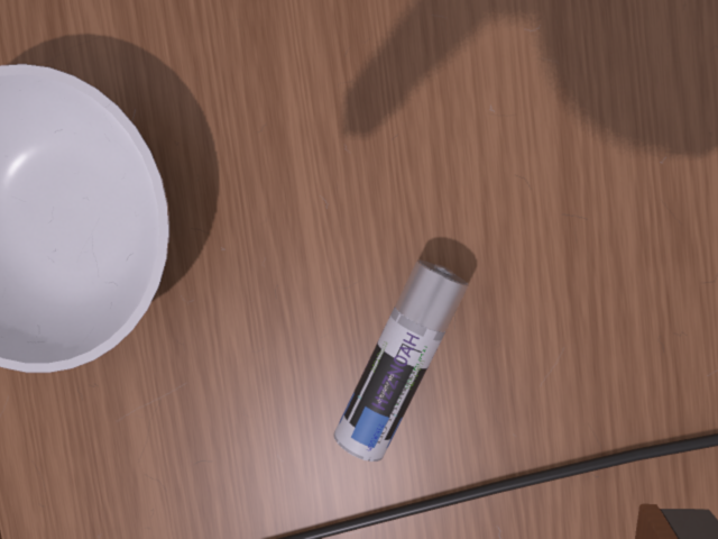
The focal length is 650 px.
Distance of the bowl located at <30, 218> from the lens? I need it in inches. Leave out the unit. 9.3
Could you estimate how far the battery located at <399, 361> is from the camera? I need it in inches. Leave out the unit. 8
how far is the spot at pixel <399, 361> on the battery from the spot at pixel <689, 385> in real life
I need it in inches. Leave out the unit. 3.7
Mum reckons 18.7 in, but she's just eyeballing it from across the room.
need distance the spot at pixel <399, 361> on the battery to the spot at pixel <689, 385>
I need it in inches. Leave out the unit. 3.7
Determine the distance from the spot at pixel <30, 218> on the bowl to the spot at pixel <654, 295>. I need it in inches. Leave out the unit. 8.5
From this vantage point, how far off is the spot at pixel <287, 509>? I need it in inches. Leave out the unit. 9.3
